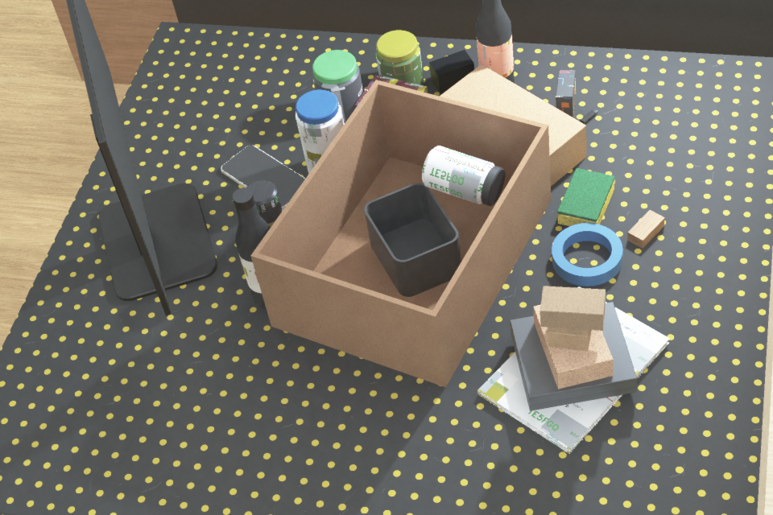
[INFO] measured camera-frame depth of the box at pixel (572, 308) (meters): 1.87
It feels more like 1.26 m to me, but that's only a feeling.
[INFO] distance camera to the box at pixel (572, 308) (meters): 1.87
